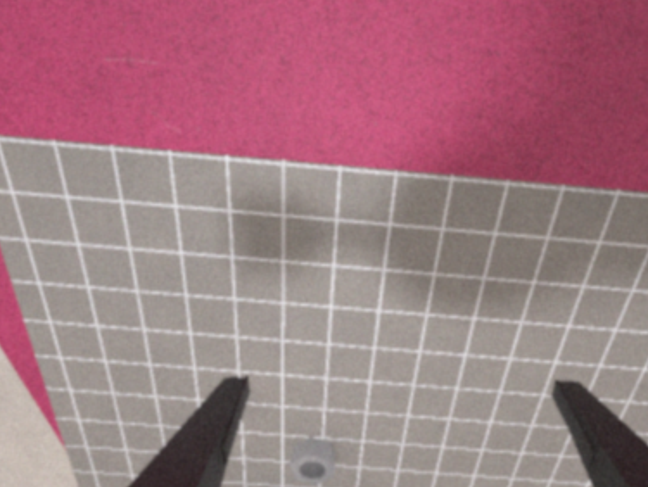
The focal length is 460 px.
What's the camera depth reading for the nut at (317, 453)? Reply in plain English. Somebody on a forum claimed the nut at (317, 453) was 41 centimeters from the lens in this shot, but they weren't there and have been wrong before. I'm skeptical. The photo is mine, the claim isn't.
The nut at (317, 453) is at a depth of 28.9 centimeters.
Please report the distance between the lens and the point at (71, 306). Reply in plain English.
The camera sees the point at (71, 306) at a depth of 26.5 centimeters.
